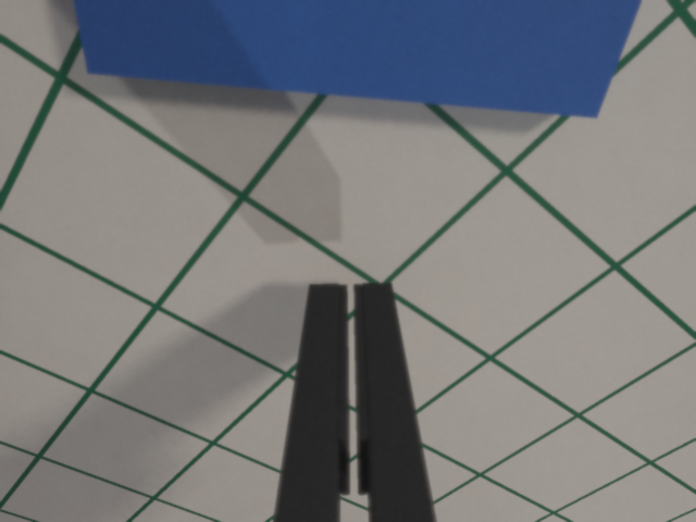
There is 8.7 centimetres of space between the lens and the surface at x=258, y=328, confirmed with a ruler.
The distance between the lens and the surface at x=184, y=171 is 7 centimetres.
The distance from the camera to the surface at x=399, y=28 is 5.4 centimetres.
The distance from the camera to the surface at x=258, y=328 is 8.7 centimetres.
